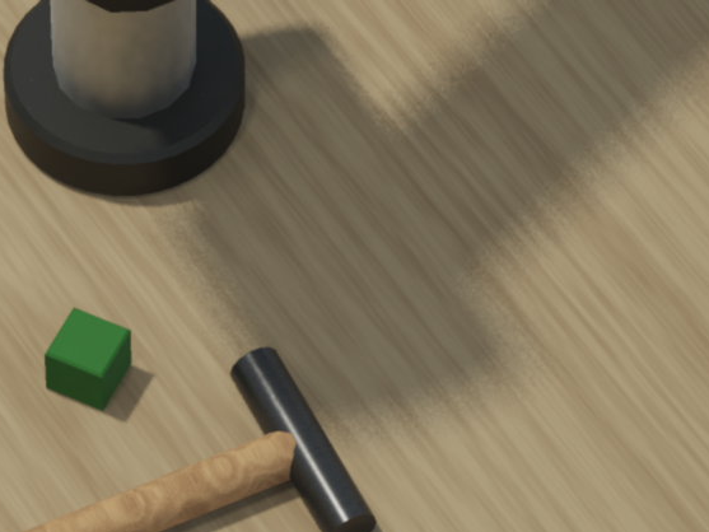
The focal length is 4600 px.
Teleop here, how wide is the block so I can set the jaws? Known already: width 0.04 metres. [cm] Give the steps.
Real span ~ 4.0 cm (as stated)
No estimate is needed, so the answer is 4.0 cm.
